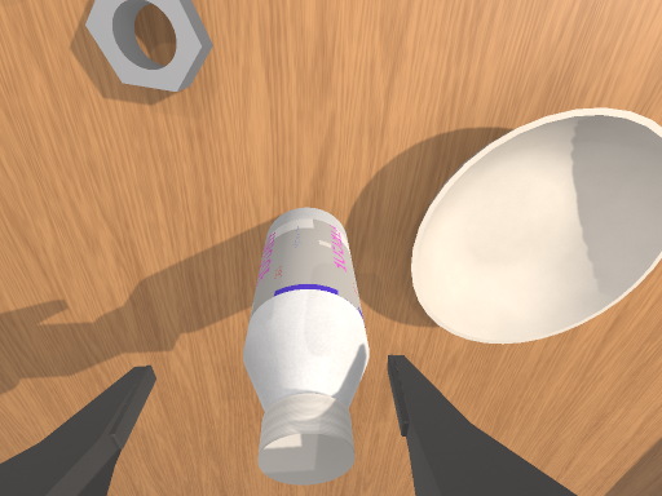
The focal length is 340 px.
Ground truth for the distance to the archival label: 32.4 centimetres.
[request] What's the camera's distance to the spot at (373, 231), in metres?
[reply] 0.216m
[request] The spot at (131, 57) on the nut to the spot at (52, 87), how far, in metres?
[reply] 0.052m
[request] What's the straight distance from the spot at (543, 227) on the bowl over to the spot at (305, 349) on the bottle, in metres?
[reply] 0.179m
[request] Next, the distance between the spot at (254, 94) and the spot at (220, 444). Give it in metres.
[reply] 0.314m
